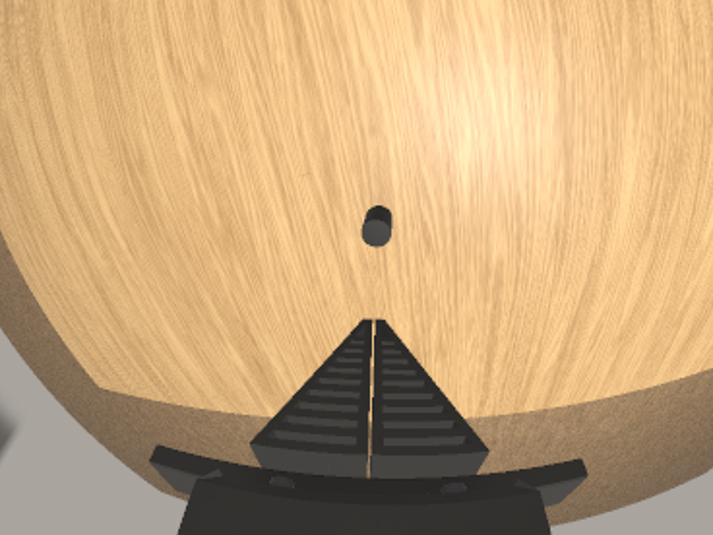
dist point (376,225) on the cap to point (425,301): 8.3 cm
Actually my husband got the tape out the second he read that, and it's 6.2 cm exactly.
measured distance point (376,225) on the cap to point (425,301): 6.2 cm
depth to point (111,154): 15.5 cm
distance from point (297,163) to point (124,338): 24.7 cm
